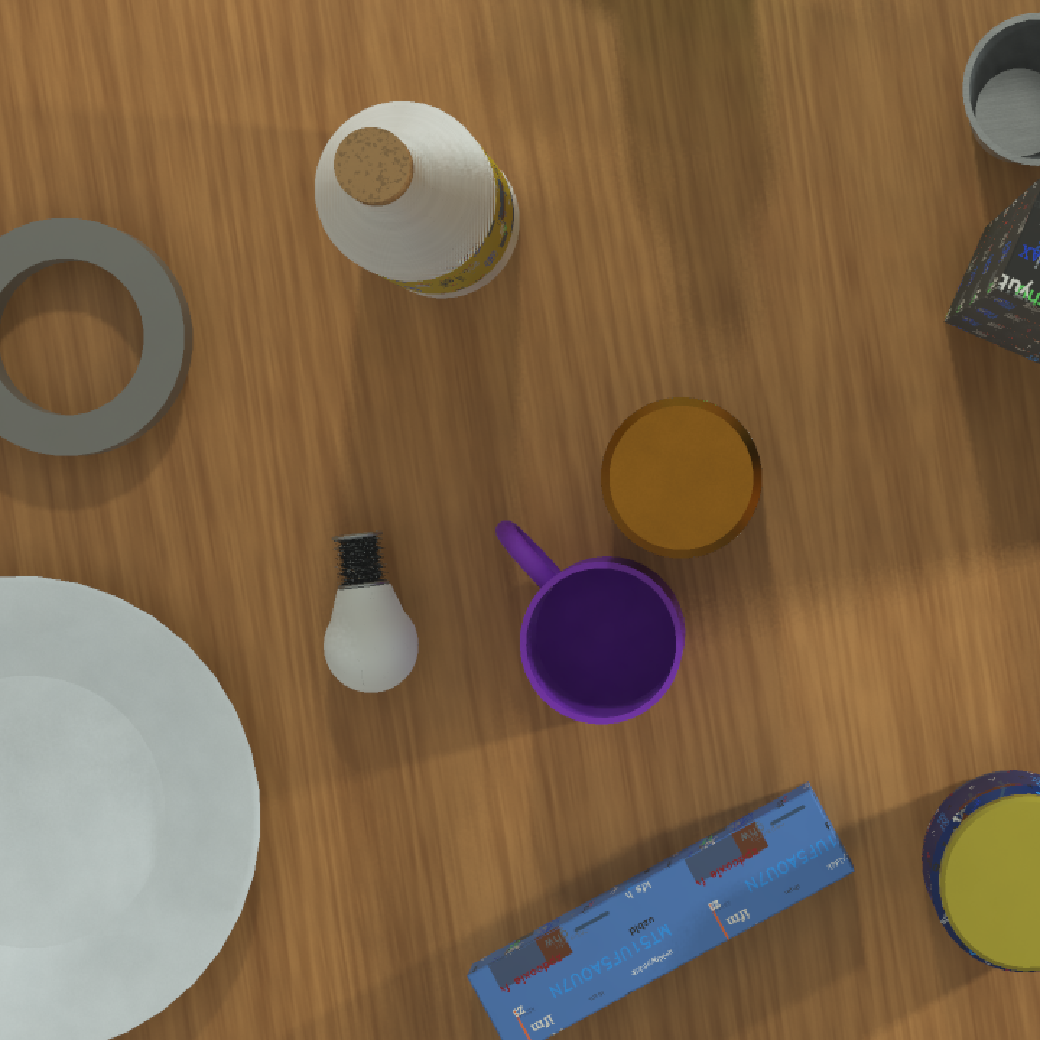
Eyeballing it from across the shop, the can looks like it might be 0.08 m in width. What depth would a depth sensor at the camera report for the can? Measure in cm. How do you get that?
Physical span ≈ 7.3 cm
Edge pixels: (601, 478), (761, 478)
Span in the image = 761 - 601 = 160 px
Focal length ≈ 3140 px
Distance from the camera = focal length * physical span / span in the image = 3140 * 7.3 / 160 = 143.3 cm
